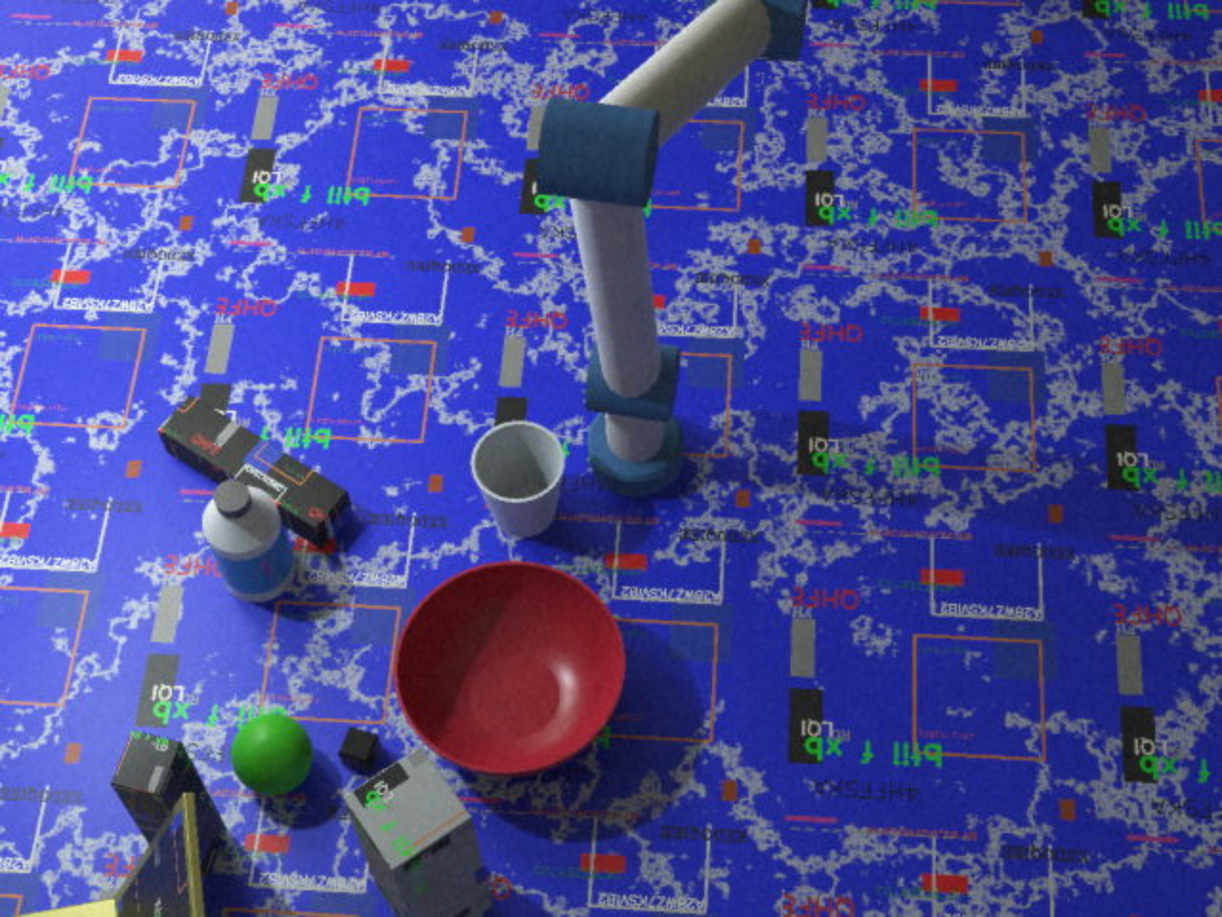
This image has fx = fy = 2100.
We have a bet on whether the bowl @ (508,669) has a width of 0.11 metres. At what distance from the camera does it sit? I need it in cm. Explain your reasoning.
Real size ≈ 18.9 cm
Endpoints: (394, 669), (623, 669)
Size in pixels = 623 - 394 = 229 px
Depth = focal length * real size / size in pixels = 2100 * 18.9 / 229 = 173.3 cm
